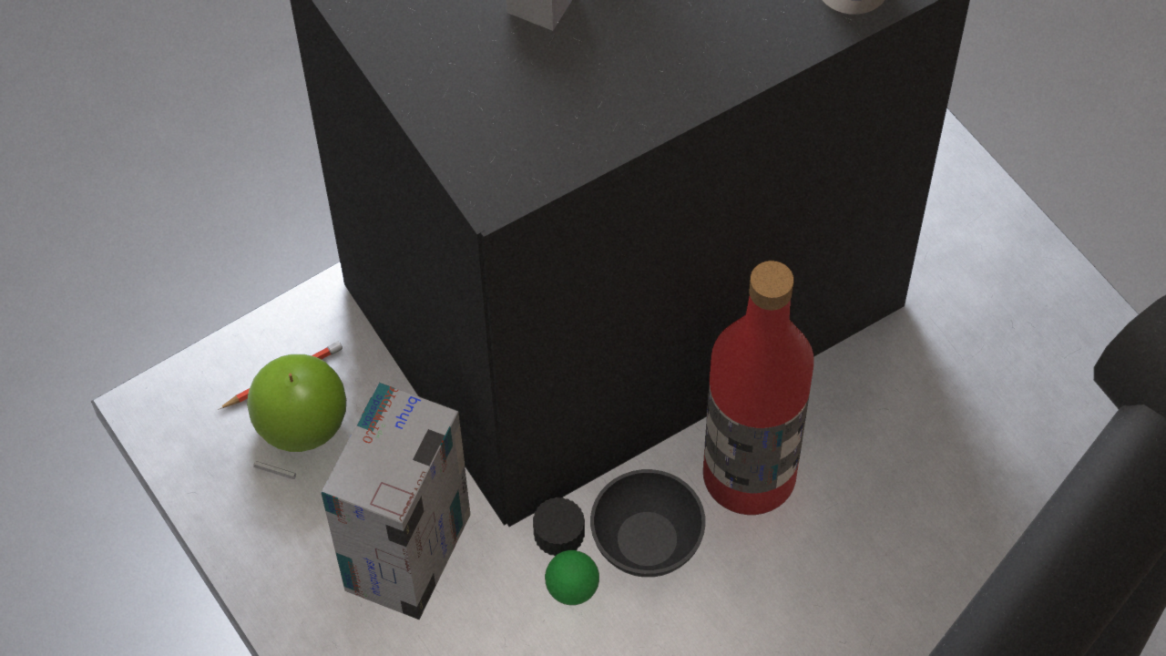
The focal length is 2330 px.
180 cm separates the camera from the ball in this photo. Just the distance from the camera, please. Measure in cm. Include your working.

Distance ≈ 180.0 cm (given)
There's nothing to calculate: the depth is 180.0 cm.
